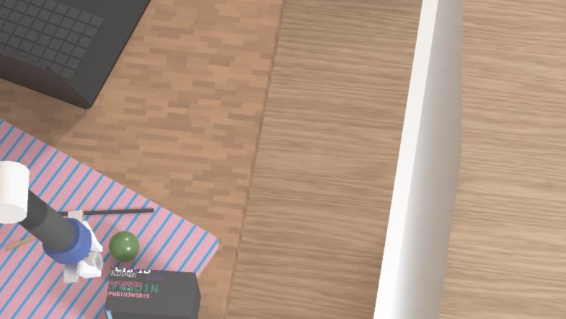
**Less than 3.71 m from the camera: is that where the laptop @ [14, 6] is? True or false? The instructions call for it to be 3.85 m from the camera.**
True

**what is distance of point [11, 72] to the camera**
3.06 m

